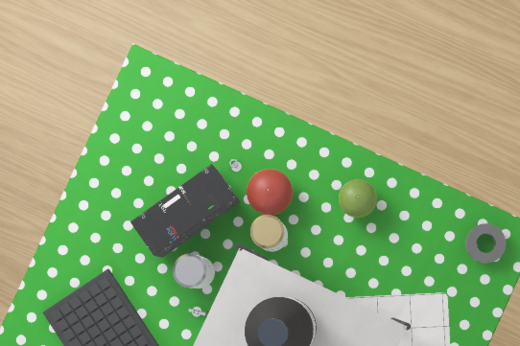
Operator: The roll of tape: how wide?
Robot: Roughly 0.06 m
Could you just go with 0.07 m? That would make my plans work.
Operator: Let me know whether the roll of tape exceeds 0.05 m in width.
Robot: Yep
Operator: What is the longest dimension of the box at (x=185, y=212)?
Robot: Roughly 0.16 m
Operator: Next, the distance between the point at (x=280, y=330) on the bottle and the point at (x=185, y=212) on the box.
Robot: Roughly 0.77 m
